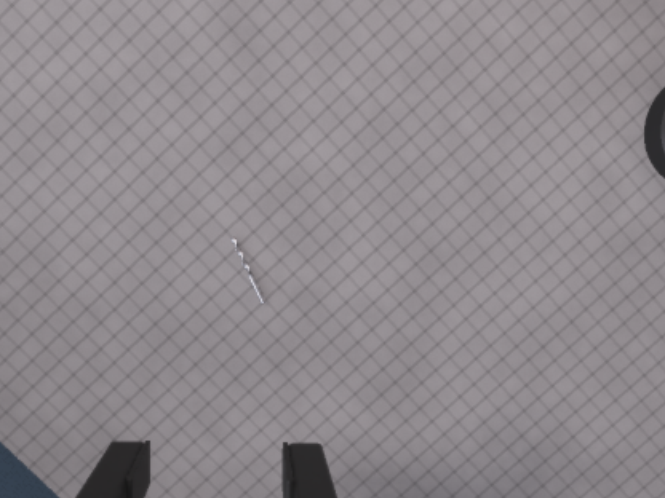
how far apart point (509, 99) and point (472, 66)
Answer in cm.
4

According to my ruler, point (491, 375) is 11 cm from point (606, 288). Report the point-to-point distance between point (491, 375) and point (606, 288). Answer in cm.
11

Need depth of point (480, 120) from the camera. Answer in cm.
41

